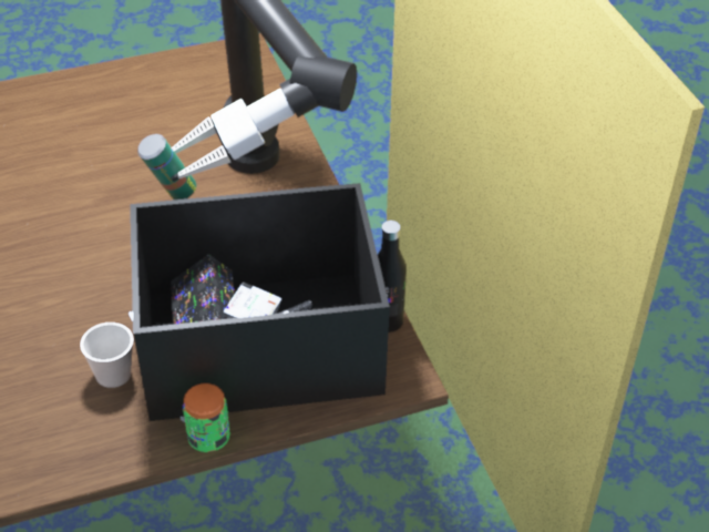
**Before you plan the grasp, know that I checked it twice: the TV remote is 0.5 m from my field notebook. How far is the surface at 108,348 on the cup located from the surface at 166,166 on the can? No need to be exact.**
0.3 m

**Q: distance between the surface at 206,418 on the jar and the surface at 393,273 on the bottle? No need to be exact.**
0.4 m

